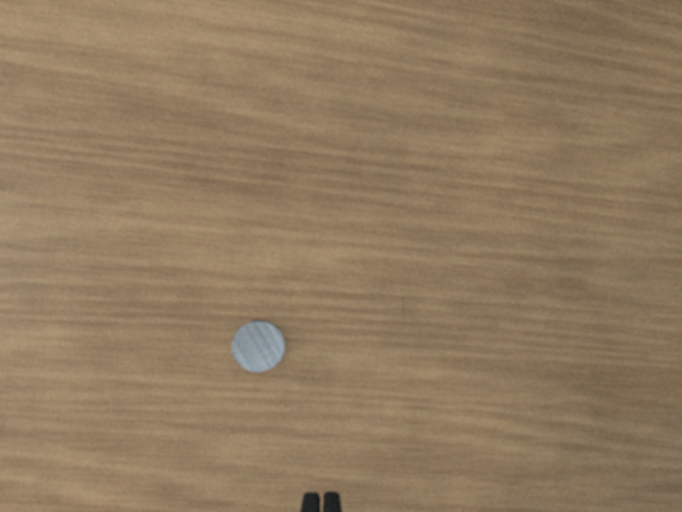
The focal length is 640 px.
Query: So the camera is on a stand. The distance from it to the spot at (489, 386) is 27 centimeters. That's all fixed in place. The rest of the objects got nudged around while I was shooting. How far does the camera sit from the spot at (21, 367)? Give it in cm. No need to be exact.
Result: 23
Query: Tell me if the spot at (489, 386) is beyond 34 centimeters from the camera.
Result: no
